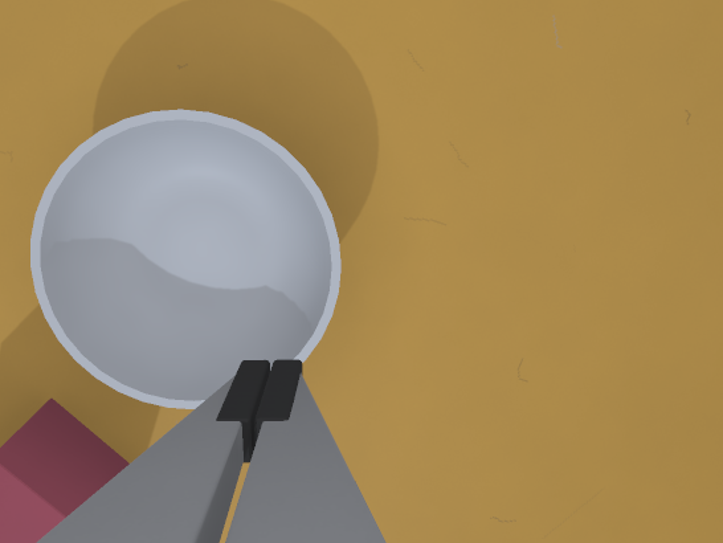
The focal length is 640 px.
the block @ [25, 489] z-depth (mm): 201
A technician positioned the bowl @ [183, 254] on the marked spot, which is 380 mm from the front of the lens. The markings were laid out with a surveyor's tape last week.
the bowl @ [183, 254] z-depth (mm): 380
